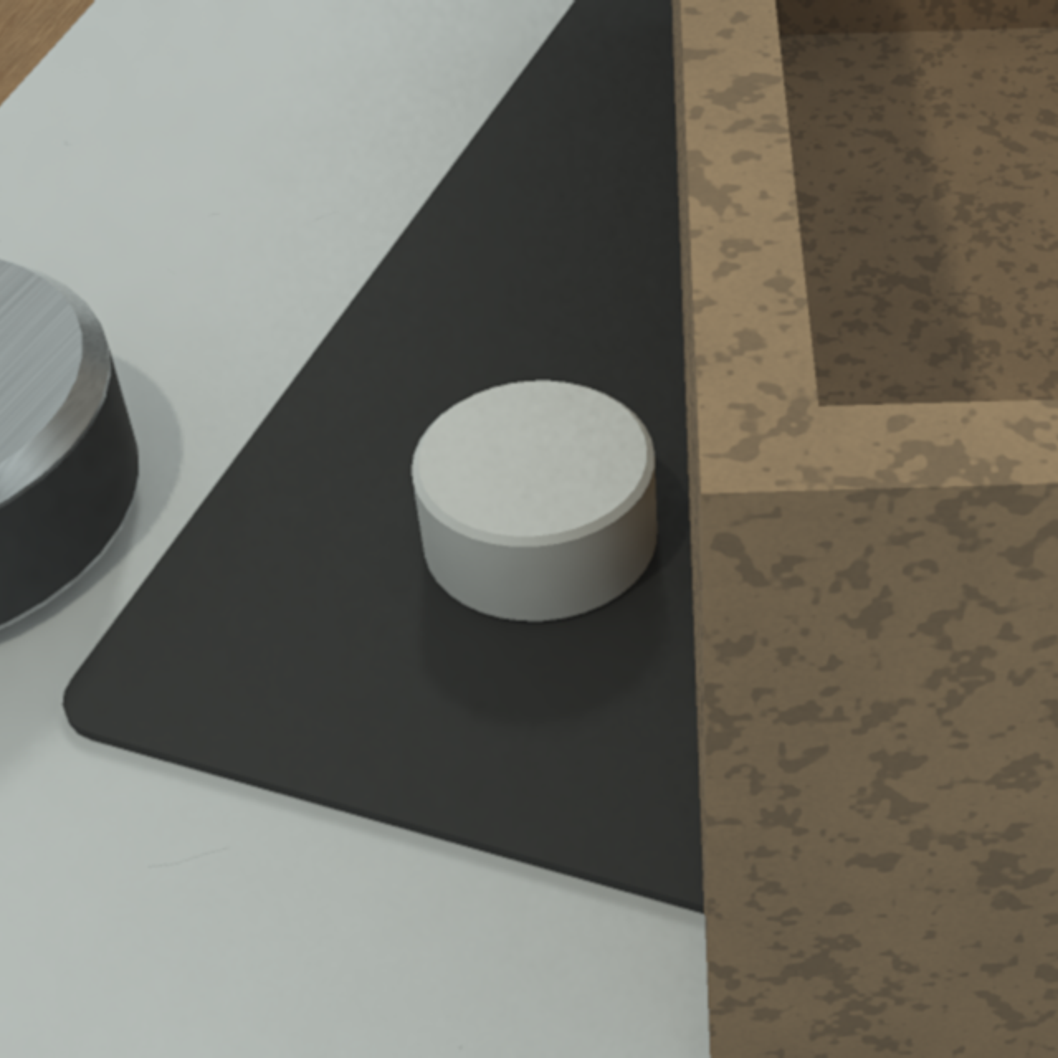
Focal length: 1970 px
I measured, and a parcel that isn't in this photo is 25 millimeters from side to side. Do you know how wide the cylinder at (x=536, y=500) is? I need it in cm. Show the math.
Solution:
Distance from the camera ≈ 35.3 cm
Edges: (417, 500), (655, 500)
Size in the image = 655 - 417 = 238 px
True size = distance from the camera · size in the image / focal length = 35.3 · 238 / 1970 = 4.3 cm
